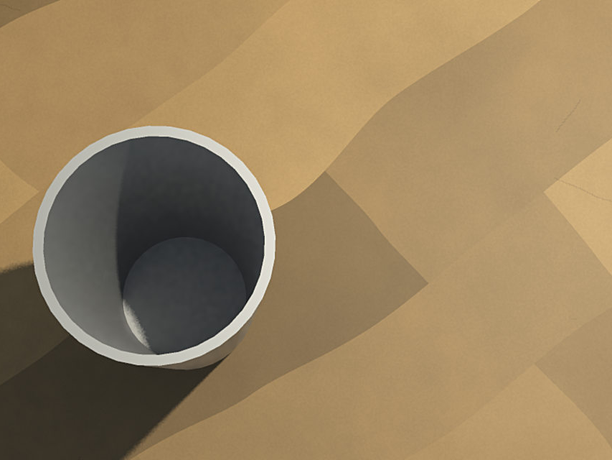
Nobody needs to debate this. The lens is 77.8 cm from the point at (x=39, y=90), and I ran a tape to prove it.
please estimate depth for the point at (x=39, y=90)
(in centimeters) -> 77.8 cm
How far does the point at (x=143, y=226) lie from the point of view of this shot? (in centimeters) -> roughly 73 cm
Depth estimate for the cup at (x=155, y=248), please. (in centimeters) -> roughly 76 cm
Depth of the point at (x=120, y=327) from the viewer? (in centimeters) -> roughly 72.9 cm
